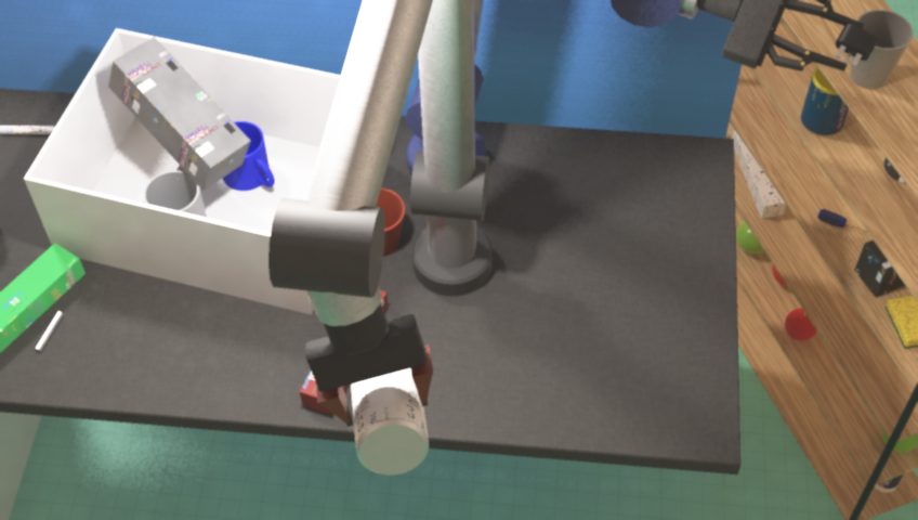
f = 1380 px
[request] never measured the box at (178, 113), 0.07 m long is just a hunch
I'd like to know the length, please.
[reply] 0.22 m
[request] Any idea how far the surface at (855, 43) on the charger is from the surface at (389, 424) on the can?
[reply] 0.78 m
